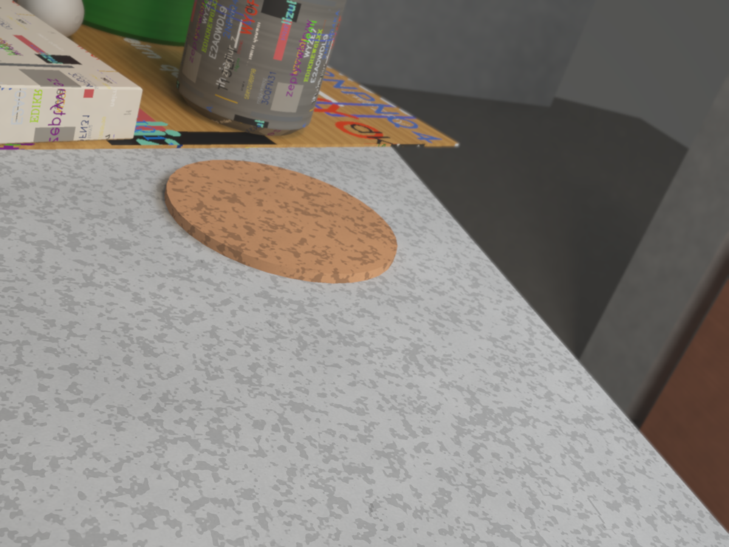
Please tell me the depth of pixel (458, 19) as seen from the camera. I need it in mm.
around 4702 millimeters
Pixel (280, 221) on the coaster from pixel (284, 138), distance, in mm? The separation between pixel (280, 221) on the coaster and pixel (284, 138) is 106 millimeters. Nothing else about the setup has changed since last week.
106 millimeters
